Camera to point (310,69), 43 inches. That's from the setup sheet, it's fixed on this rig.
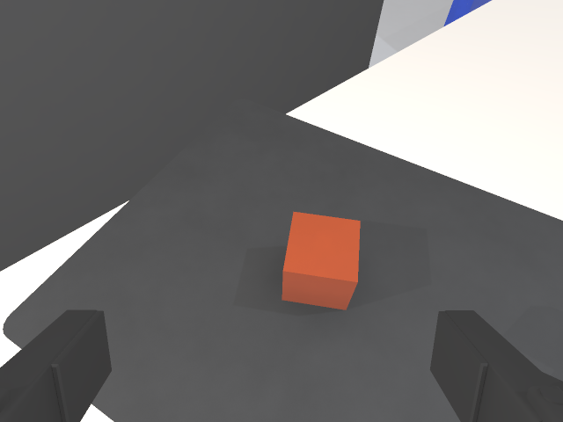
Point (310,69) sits 43 inches from the camera.
